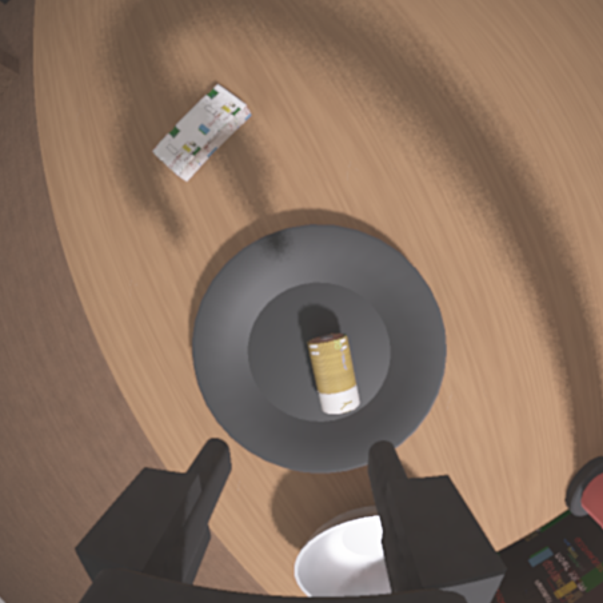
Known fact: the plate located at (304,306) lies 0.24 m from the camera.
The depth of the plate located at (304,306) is 0.24 m.
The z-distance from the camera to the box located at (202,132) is 0.22 m.
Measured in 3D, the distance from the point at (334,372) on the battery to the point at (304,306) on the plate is 0.05 m.
